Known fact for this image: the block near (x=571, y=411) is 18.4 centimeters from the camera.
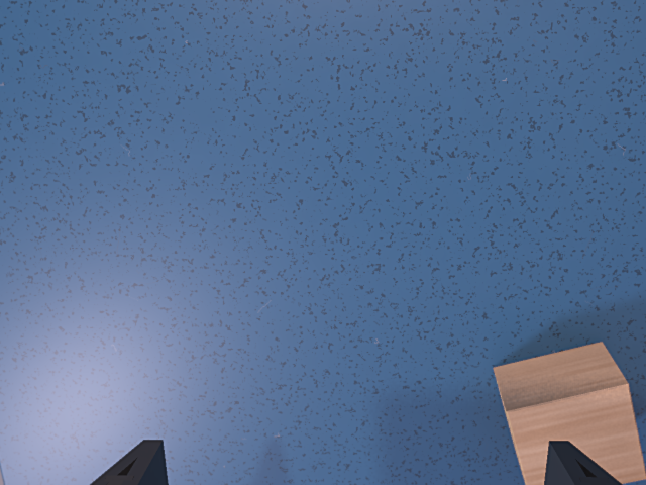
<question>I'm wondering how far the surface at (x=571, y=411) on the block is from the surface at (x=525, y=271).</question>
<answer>4.1 centimeters.</answer>
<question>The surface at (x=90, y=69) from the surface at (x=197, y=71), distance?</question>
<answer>2.9 centimeters.</answer>
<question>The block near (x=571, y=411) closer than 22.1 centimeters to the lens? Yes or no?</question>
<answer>Yes.</answer>
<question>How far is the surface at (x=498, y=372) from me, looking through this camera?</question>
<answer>20.4 centimeters.</answer>
